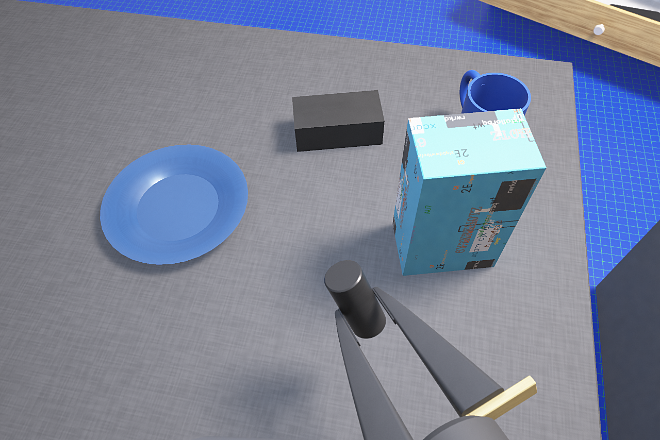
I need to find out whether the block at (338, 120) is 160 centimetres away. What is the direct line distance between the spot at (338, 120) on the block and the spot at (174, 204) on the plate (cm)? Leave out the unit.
21.6
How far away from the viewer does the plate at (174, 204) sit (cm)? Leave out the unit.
58.9
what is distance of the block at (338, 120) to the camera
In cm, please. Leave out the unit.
60.5
